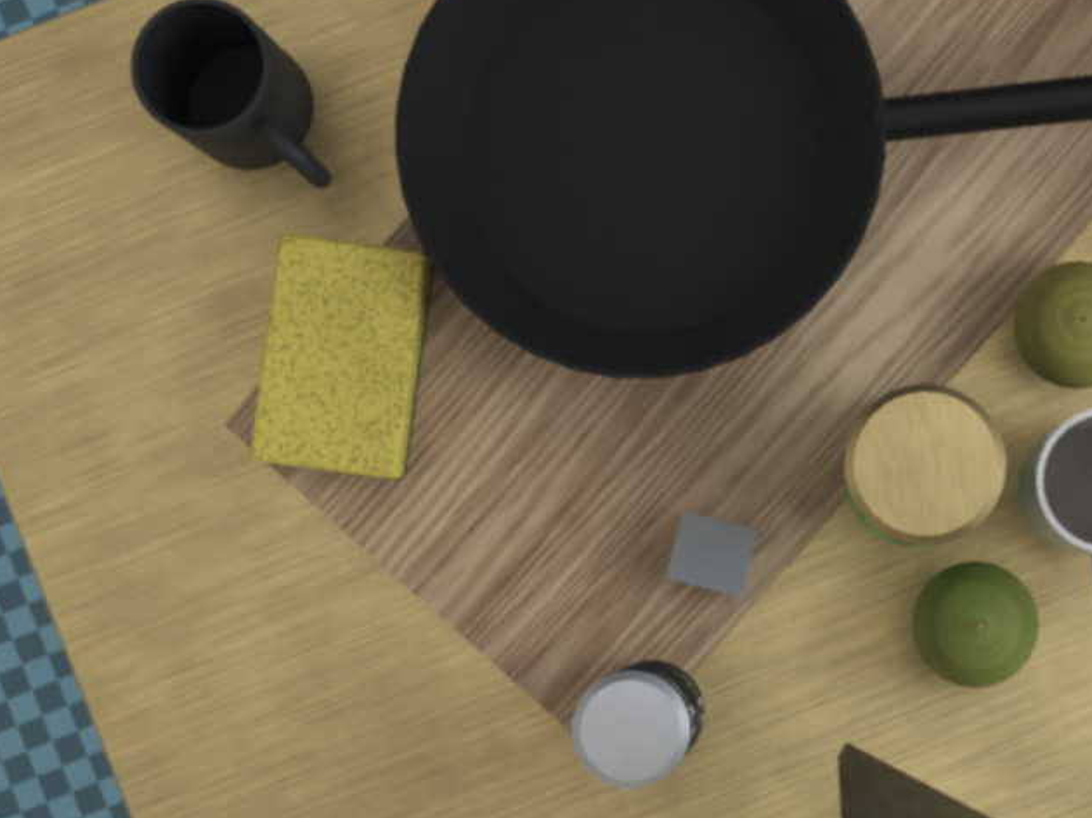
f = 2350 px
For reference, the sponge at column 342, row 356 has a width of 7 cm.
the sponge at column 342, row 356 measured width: 7 cm
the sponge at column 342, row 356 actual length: 10 cm
